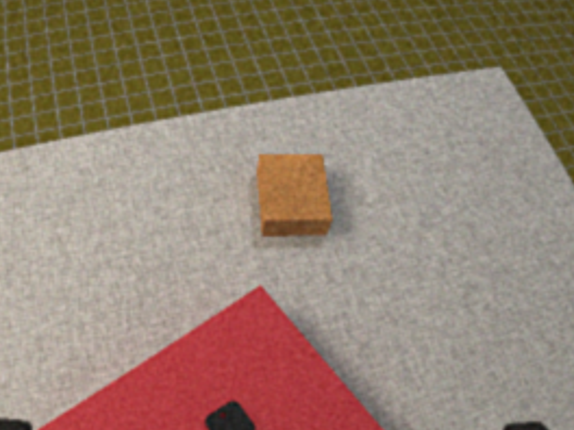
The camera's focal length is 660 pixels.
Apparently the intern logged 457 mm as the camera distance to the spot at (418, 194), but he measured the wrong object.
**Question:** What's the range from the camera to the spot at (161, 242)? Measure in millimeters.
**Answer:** ~499 mm

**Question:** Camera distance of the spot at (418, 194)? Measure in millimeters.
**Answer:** ~553 mm

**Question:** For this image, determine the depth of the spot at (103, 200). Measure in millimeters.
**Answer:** ~511 mm

